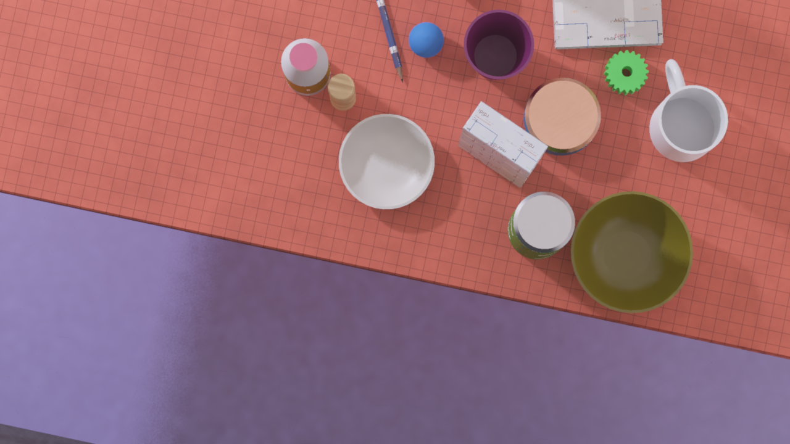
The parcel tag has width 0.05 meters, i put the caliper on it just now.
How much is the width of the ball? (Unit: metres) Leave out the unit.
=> 0.04
